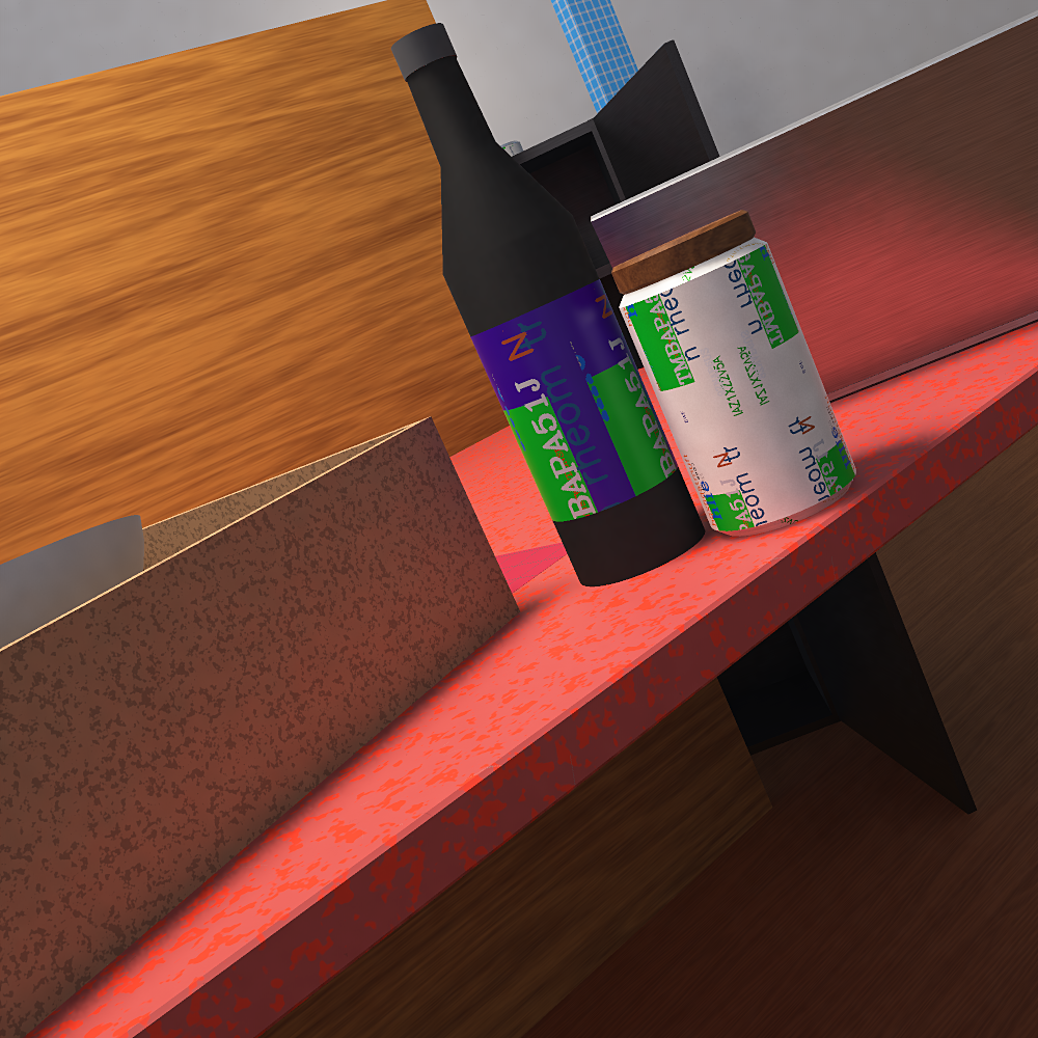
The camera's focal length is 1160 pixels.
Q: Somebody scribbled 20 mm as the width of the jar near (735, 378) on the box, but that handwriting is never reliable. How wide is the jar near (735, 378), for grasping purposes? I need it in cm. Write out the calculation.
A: Distance ≈ 59.1 cm
Opposite edges: (662, 410), (807, 349)
Apparent span = √((807 - 662)² + (410 - 349)²) = 157 px
Physical span = distance × apparent span / focal length = 59.1 × 157 / 1160 = 8.0 cm
